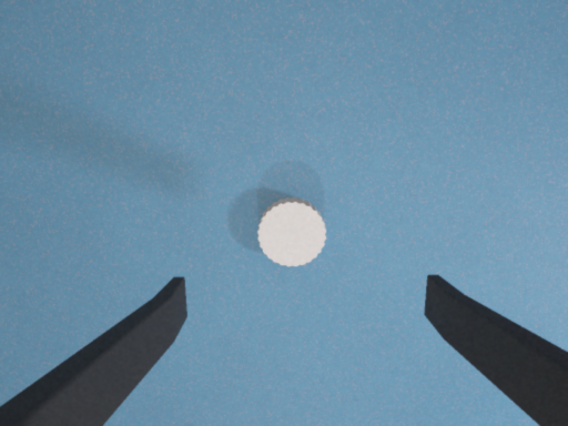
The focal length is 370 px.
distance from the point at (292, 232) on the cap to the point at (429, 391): 16.1 centimeters.
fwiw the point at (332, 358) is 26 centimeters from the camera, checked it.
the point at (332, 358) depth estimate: 26 centimeters.
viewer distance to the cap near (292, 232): 22.2 centimeters.
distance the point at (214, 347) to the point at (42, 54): 21 centimeters.
